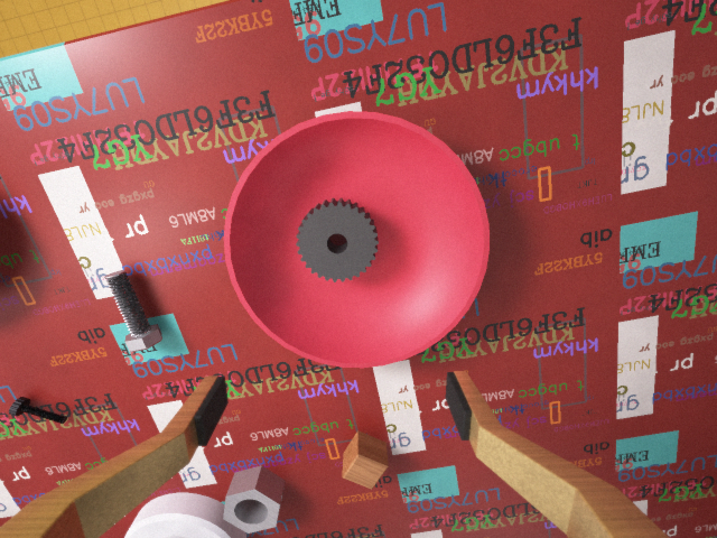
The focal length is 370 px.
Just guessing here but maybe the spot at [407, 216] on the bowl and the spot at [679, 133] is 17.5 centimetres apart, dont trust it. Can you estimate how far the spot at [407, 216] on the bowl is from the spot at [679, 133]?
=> about 15.4 centimetres
